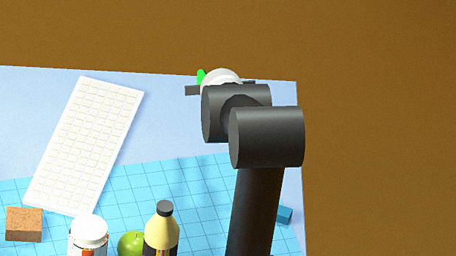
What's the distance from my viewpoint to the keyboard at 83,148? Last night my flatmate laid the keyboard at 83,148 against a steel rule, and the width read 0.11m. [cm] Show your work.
Physical span ≈ 11.0 cm (from the question)
Endpoints: (53, 134), (114, 161)
Span in the image = sqrt((114 - 53)^2 + (161 - 134)^2) = 67 px
Focal length ≈ 2510 px
Distance from the camera = focal length * physical span / span in the image = 2510 * 11.0 / 67 = 412.1 cm
